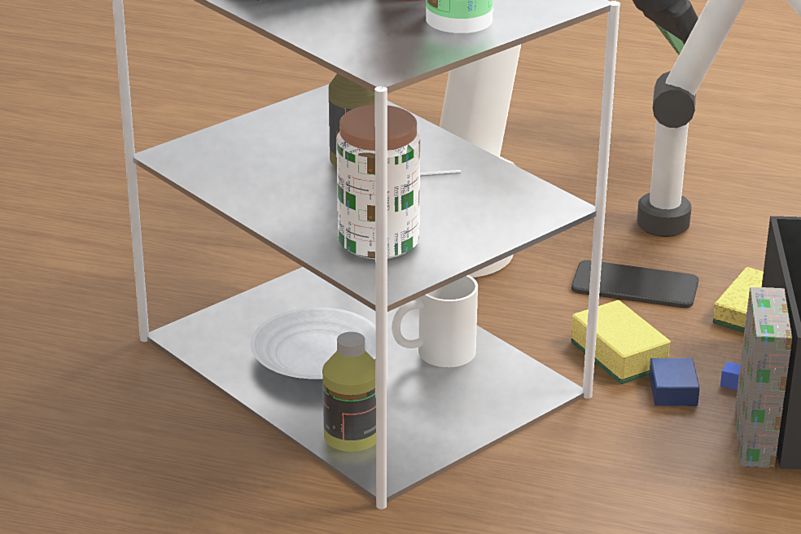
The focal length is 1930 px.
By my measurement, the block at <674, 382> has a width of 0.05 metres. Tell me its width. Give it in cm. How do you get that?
Physical size: about 5.0 cm (as stated)
No estimate is needed, so the answer is 5.0 cm.
